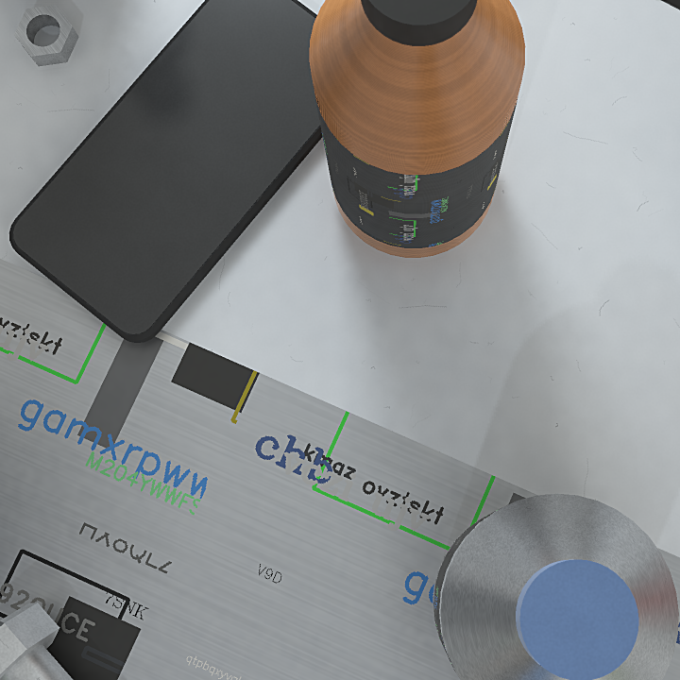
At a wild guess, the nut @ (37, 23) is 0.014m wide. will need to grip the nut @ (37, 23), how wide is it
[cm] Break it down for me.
Distance ~ 48.8 cm
Edge pixels: (26, 51), (66, 19)
Span in pixels = sqrt((66 - 26)**2 + (51 - 19)**2) = 51 px
Focal length ~ 1290 px
Physical span = distance * span in pixels / focal length = 48.8 * 51 / 1290 = 1.9 cm
